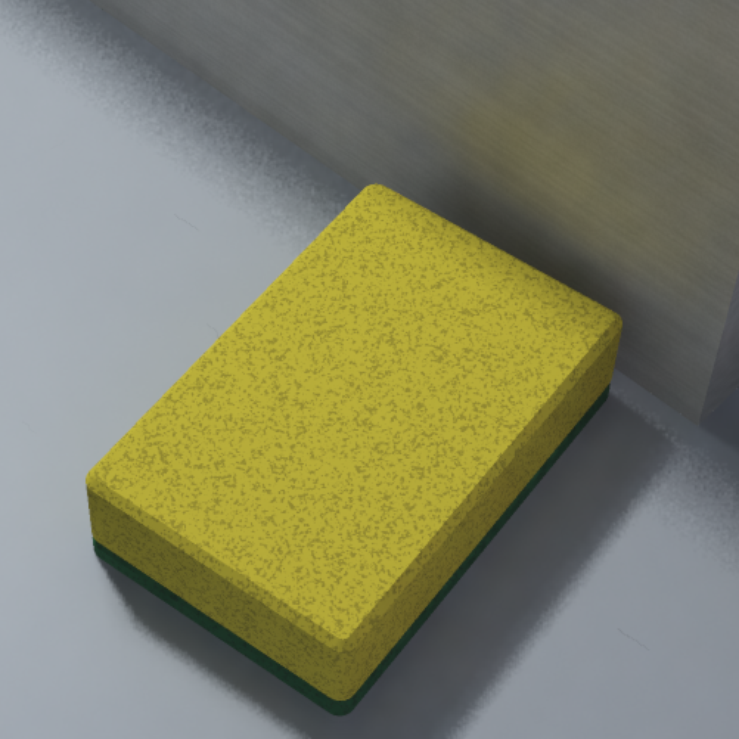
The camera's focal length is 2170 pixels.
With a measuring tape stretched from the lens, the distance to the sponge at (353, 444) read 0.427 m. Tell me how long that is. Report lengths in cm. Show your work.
Depth: about 42.7 cm (given)
Edge pixels: (196, 621), (499, 250)
Size in pixels = sqrt((499 - 196)^2 + (621 - 250)^2) = 479 px
Real size = depth * size in pixels / focal length = 42.7 * 479 / 2170 = 9.4 cm
